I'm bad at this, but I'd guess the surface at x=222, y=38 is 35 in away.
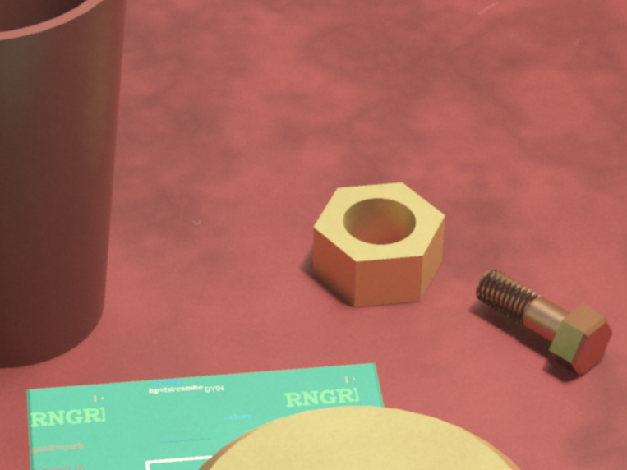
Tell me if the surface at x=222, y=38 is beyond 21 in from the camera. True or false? True.
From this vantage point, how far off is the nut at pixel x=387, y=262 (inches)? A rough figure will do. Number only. 26
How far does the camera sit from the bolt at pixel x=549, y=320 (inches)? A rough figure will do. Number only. 25
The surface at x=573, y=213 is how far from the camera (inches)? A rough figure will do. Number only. 27
